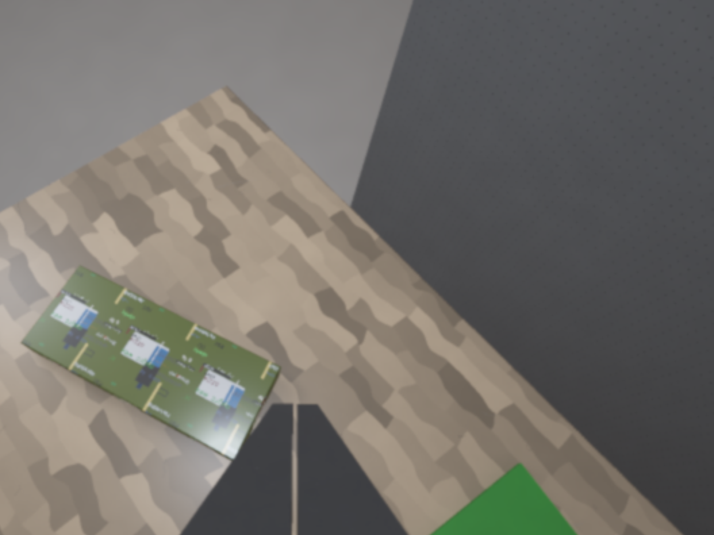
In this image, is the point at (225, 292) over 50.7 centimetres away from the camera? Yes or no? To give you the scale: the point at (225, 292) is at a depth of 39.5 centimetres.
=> No
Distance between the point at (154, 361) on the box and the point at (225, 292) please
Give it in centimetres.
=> I get 8.1 centimetres.
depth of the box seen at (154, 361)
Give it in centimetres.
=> That's 33.9 centimetres.
